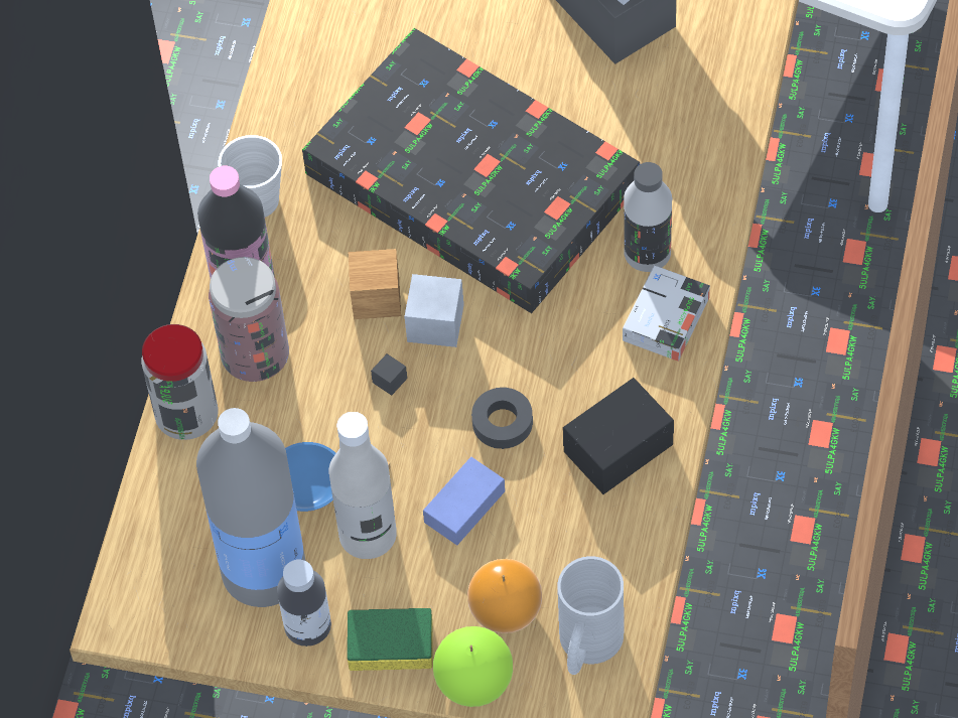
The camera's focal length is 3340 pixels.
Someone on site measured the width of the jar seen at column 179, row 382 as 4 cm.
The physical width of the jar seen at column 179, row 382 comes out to 4 cm.
